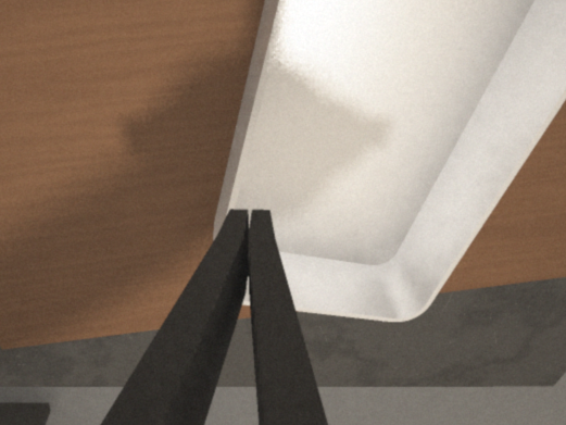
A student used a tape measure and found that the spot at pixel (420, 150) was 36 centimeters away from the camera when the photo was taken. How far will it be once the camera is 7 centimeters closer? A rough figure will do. 29 centimeters
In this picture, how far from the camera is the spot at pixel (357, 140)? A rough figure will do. 35 centimeters
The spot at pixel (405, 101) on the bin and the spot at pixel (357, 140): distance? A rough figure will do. 5 centimeters
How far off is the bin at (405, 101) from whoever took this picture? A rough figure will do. 33 centimeters
